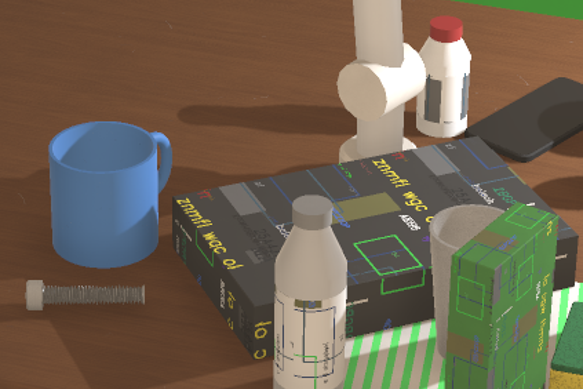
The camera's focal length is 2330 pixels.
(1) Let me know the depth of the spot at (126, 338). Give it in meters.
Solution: 1.87 metres.
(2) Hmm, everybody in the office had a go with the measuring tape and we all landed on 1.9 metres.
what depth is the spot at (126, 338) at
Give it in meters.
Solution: 1.9 metres.
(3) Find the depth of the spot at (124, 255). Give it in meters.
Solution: 1.99 metres.
